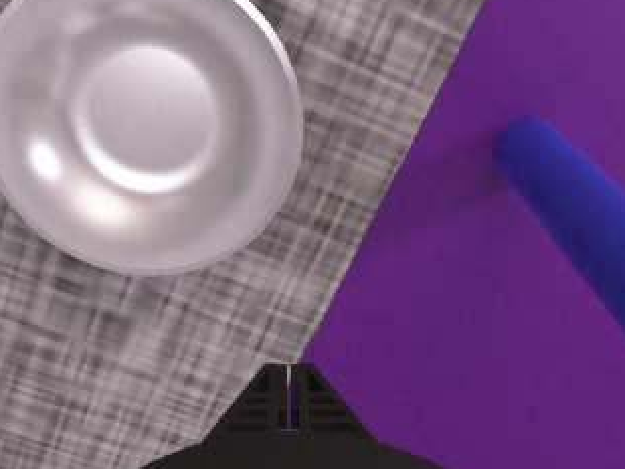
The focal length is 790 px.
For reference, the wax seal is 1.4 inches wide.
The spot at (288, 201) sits 13.8 inches from the camera.
